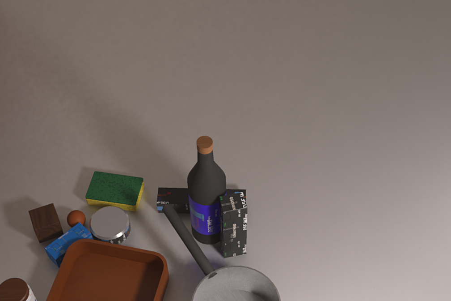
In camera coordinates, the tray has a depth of 5ft.
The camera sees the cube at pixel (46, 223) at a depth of 5ft.
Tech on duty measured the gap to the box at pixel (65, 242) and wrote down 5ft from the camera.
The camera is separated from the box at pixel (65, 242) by 5ft.
